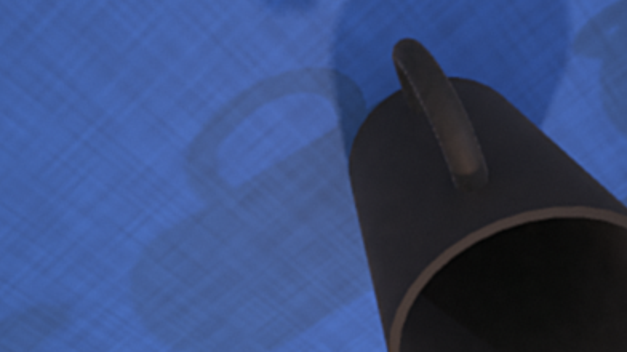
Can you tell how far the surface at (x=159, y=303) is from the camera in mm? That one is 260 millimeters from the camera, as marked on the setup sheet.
260 millimeters

